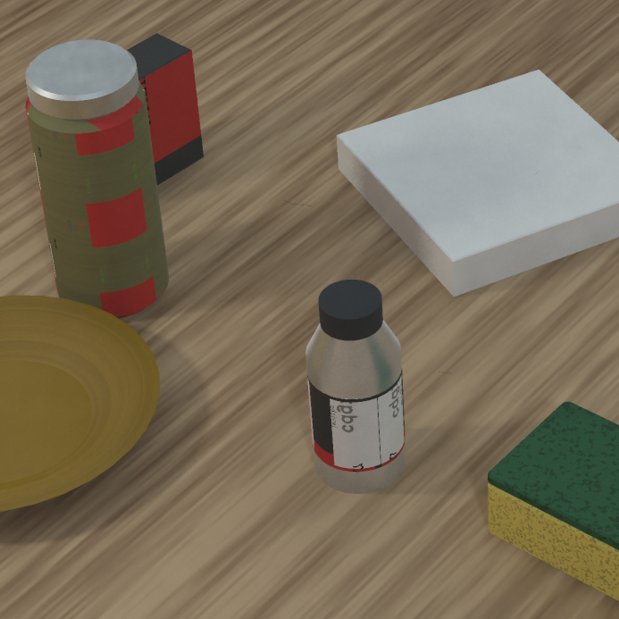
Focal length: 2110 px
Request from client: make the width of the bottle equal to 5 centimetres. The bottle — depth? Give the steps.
Real span ≈ 4.5 cm
Opposite edges: (309, 389), (402, 383)
Apparent span = sqrt((402 - 309)^2 + (389 - 383)^2) = 93 px
Distance from the camera = focal length * real span / apparent span = 2110 * 4.5 / 93 = 102.1 cm
